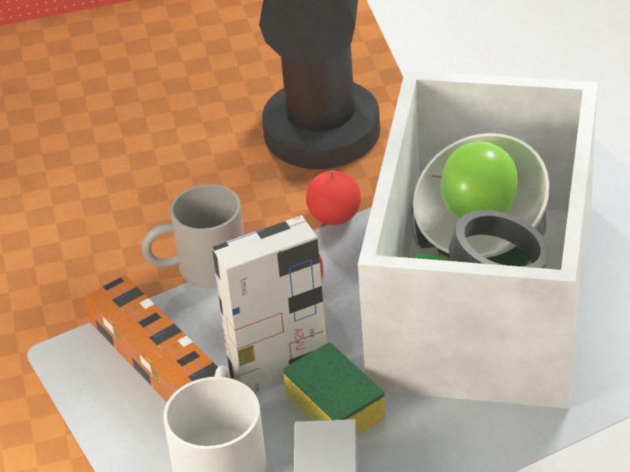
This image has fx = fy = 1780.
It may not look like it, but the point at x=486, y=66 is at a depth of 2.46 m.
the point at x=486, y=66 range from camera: 2.46 m
